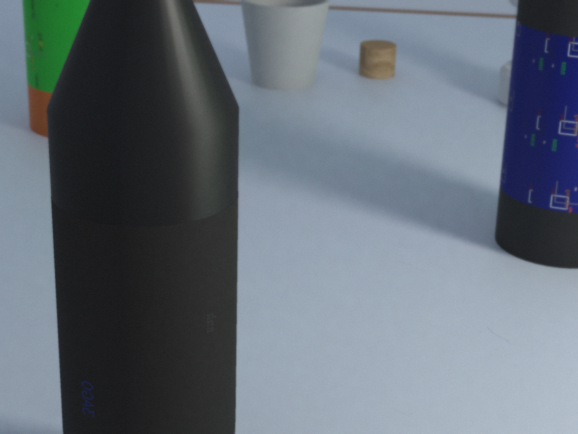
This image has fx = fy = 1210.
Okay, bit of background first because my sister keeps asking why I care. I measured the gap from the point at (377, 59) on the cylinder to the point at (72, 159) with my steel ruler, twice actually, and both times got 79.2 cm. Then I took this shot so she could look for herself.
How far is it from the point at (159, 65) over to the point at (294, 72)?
73 cm
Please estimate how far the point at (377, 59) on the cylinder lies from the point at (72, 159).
79.2 cm
